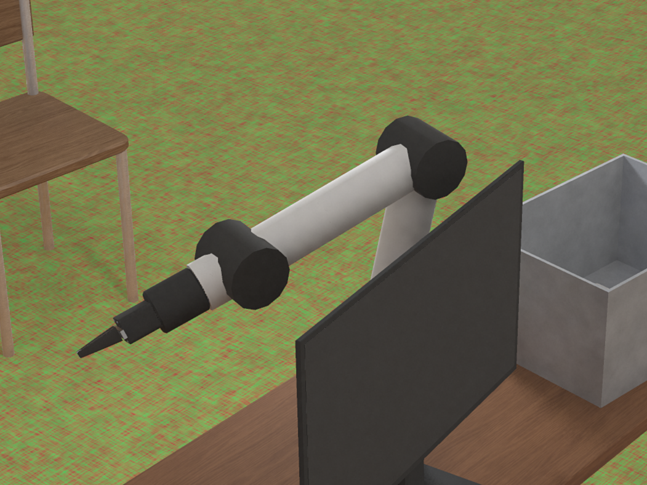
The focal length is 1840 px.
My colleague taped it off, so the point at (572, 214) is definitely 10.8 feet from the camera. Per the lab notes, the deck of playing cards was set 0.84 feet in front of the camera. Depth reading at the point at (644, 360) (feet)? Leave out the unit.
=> 10
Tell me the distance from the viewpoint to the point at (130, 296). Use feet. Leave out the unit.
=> 15.6
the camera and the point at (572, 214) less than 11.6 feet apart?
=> yep
